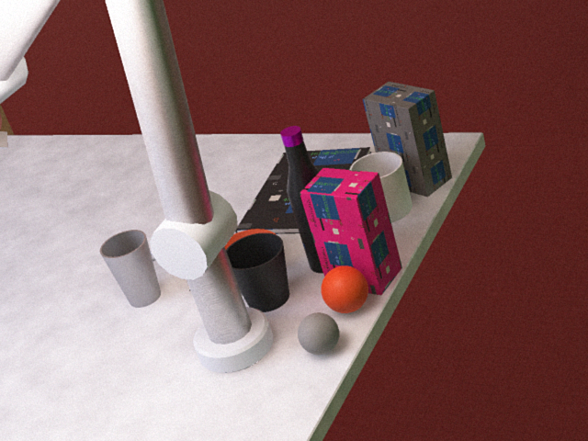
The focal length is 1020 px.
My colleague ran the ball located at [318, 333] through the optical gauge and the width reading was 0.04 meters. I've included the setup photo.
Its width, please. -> 0.04 meters.
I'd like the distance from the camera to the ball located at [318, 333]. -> About 1 meter.
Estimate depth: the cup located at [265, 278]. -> About 1.08 meters.
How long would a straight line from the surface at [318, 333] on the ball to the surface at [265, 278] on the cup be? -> About 0.11 meters.
